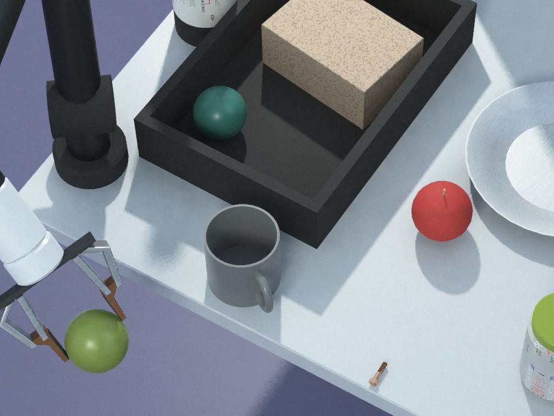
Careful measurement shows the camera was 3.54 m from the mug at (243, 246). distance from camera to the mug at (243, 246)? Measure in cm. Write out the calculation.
Distance ≈ 354.0 cm, as given
No estimate is needed, so the answer is 354.0 cm.
